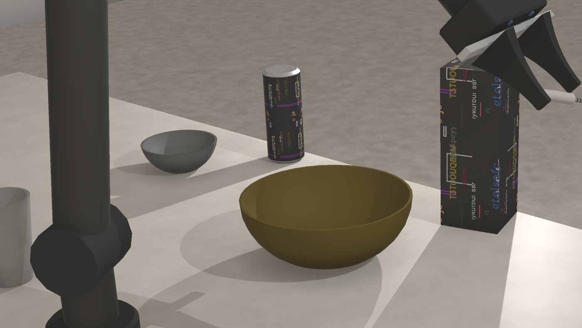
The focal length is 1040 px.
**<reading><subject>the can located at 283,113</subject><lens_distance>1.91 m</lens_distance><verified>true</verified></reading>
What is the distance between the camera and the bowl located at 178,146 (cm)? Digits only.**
200.4

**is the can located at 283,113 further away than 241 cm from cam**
No

